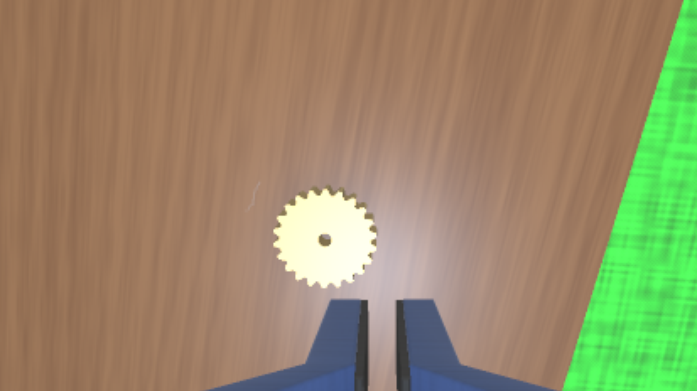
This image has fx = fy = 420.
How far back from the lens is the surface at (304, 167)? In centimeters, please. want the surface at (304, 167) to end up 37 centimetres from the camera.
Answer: 16.9 centimetres
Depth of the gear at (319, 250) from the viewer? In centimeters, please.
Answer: 16.8 centimetres
